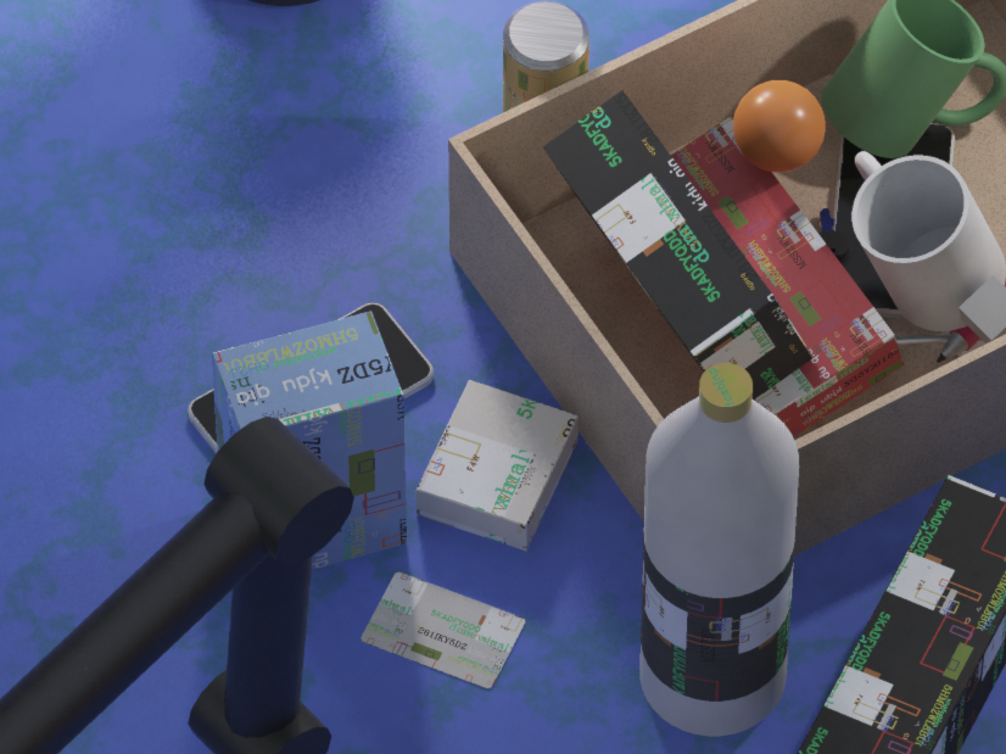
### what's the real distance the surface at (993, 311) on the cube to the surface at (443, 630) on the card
1.3ft

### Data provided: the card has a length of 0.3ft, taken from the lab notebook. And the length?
0.3ft

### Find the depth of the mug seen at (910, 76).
15.7ft

